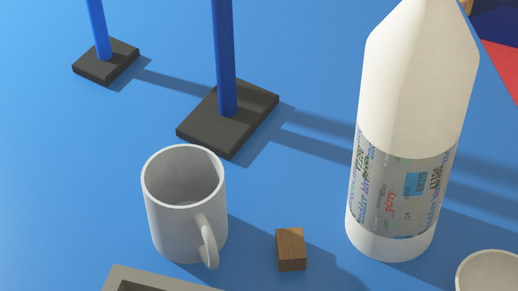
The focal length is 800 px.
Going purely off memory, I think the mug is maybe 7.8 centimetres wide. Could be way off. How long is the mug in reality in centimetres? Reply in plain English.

Looks like 11.6 centimetres.

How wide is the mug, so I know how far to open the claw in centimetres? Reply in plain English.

My estimate is 7.3 centimetres.

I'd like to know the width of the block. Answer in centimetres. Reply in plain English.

About 2.7 centimetres across.

